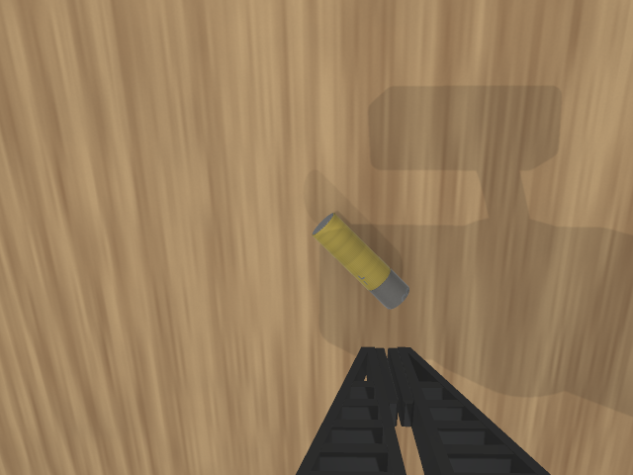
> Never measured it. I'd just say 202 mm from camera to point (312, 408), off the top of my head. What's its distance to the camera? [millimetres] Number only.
229
